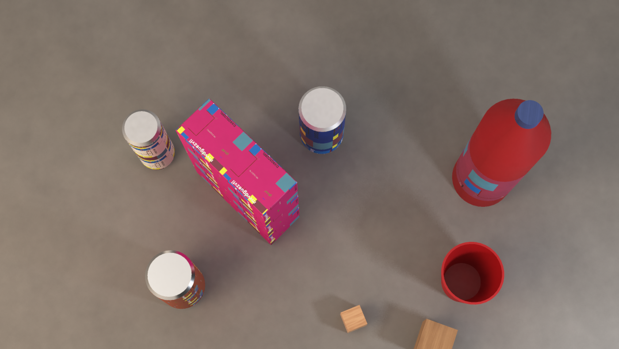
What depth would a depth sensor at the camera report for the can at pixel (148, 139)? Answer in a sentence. The scene depth at the can at pixel (148, 139) is 121.1 cm.
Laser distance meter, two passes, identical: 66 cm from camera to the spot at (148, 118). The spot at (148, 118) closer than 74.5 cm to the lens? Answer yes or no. Yes
